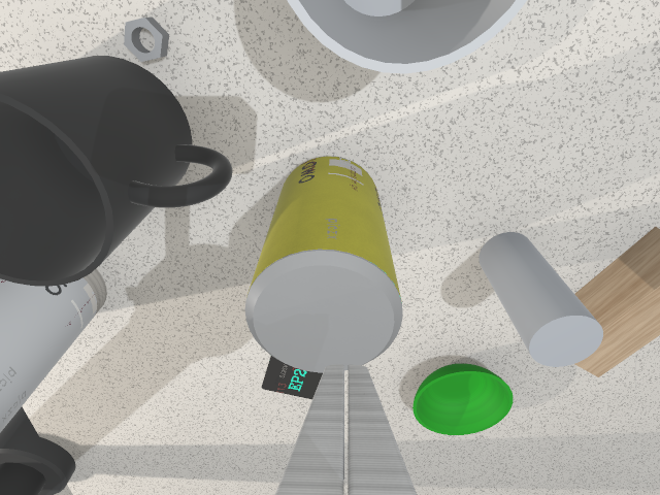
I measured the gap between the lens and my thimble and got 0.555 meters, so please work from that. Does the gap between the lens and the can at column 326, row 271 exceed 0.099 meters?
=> yep
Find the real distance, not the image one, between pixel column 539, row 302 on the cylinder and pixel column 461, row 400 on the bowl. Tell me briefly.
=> 0.184 meters or so.
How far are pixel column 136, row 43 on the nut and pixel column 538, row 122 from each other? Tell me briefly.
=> Looks like 0.235 meters.
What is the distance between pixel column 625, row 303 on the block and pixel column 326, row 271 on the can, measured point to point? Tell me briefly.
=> Roughly 0.233 meters.
